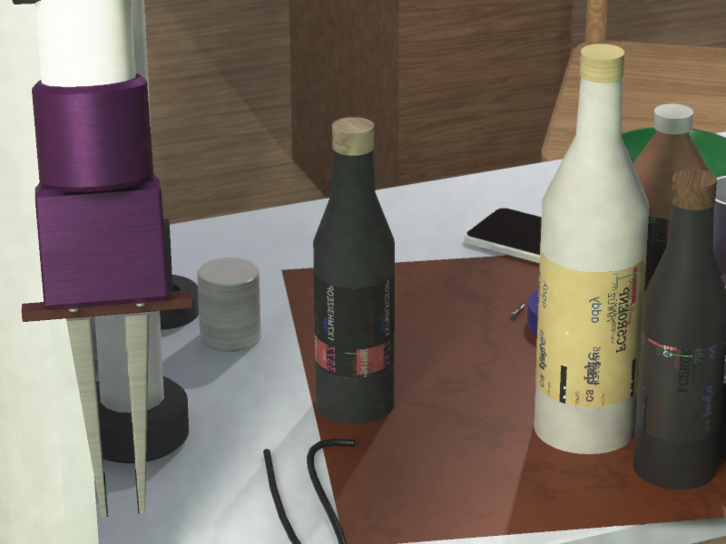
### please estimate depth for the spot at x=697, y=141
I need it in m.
2.11 meters

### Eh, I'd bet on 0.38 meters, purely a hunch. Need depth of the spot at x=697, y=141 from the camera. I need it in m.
2.11 meters

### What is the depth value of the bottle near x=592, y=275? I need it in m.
1.58 meters

